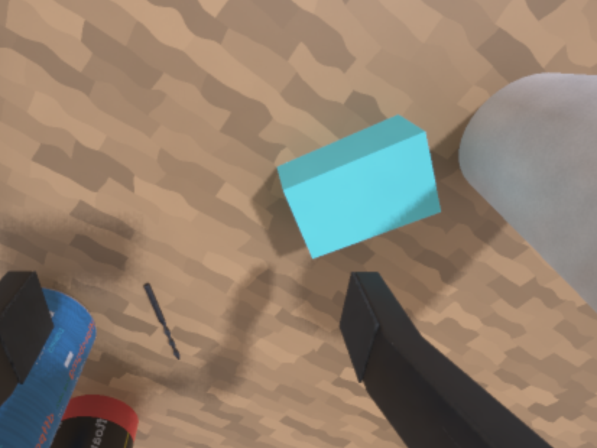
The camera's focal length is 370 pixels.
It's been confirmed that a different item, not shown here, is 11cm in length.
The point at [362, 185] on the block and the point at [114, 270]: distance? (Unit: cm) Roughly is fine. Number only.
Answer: 12
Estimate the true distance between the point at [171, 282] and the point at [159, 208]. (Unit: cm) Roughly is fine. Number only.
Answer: 4
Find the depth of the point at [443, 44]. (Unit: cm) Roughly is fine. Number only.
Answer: 15
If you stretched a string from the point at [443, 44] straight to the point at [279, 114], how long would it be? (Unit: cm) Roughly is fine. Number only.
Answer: 6
